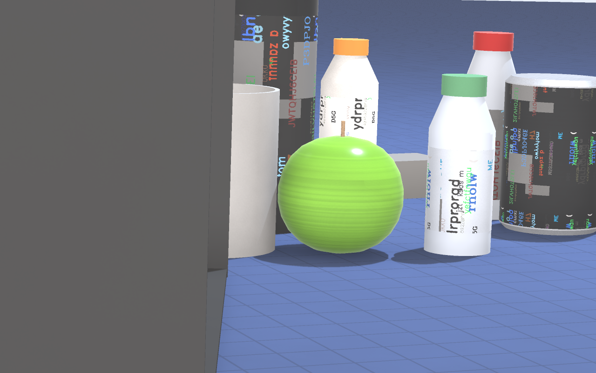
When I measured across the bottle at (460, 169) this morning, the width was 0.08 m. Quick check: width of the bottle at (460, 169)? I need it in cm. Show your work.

True span = 8.0 cm, as given
There's nothing to calculate: the width is 8.0 cm.
